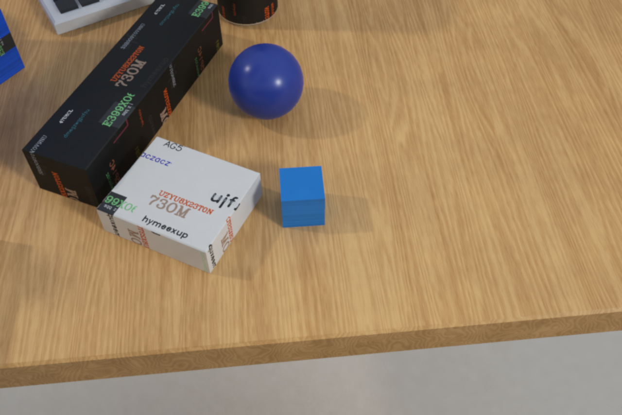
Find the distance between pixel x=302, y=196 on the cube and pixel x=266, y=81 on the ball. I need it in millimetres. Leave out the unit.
97
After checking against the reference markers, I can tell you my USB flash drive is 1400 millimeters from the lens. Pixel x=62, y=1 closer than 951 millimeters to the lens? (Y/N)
Y
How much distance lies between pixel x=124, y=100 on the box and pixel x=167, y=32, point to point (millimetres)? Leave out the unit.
79
